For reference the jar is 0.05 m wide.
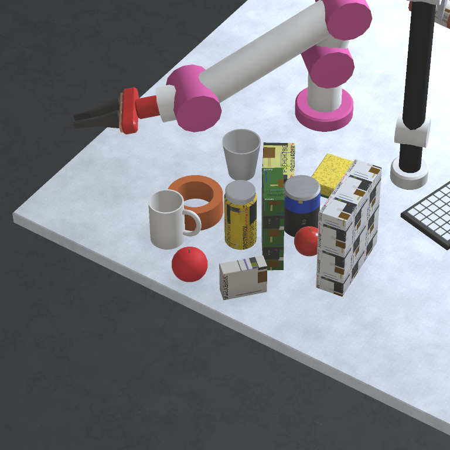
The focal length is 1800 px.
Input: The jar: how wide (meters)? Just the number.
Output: 0.05
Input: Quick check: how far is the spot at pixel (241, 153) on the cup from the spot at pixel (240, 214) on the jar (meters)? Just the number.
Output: 0.22
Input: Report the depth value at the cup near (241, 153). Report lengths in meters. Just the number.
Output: 3.03
